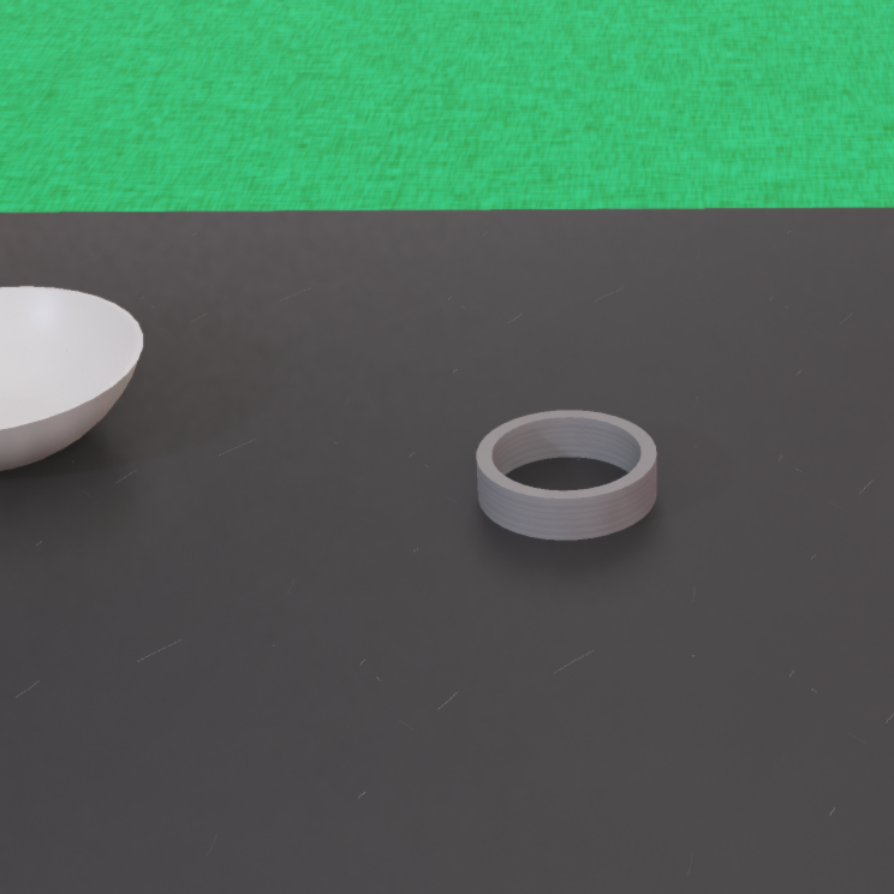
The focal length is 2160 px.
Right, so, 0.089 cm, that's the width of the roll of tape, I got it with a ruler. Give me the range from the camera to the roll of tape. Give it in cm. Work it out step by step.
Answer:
0.089 cm can't be right, so I'll go by the picture.
Real size ≈ 8.9 cm
Edges: (477, 475), (655, 475)
Apparent size = 655 - 477 = 178 px
Depth = focal length * real size / apparent size = 2160 * 8.9 / 178 = 108.0 cm
